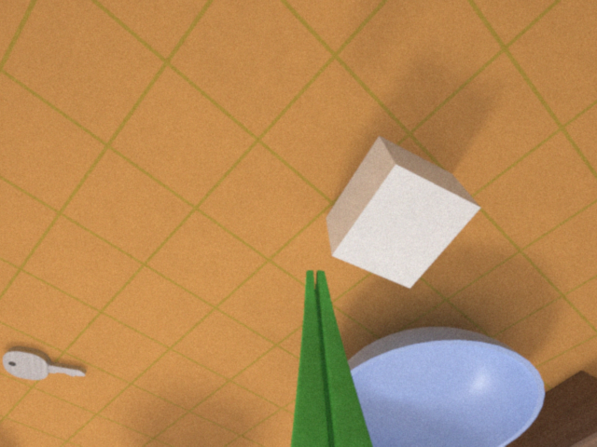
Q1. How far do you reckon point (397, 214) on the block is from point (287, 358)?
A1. Approximately 12.2 cm

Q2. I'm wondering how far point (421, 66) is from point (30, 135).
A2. Approximately 14.9 cm

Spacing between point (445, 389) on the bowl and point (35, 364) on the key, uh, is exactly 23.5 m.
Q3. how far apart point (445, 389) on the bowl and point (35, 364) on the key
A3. 23.5 m can't be right. It looks like about 23.5 cm.

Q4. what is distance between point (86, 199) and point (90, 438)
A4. Approximately 18.9 cm

